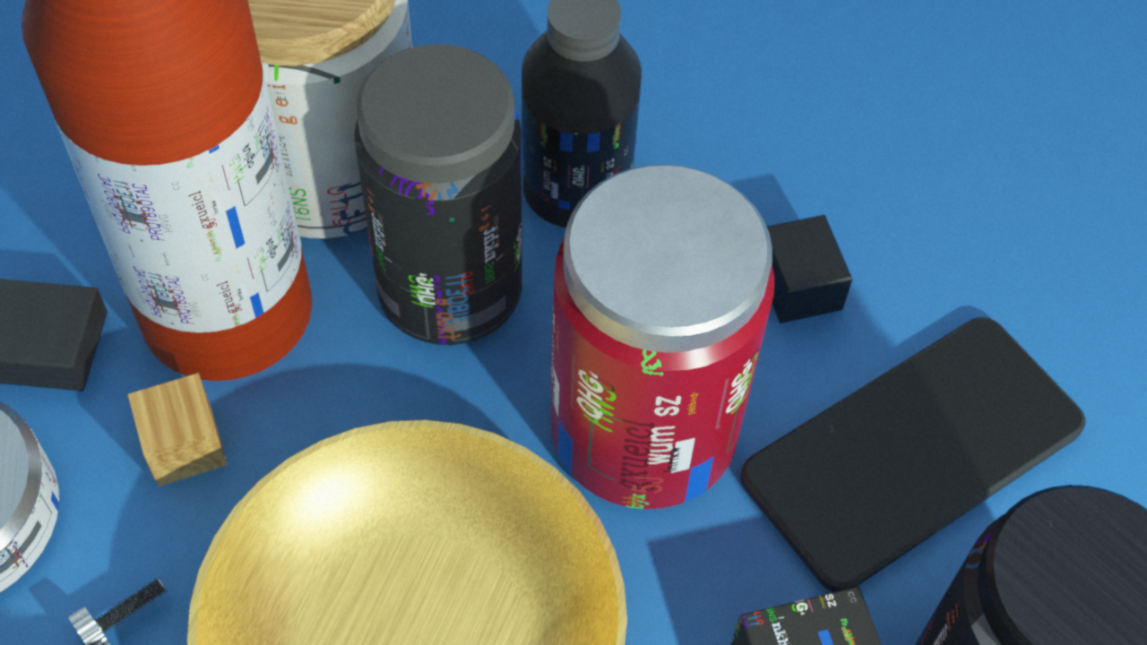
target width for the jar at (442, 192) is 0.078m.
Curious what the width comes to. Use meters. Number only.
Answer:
0.062
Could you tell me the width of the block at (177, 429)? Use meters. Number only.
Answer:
0.03
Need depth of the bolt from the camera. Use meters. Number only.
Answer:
0.586
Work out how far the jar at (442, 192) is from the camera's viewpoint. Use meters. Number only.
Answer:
0.581
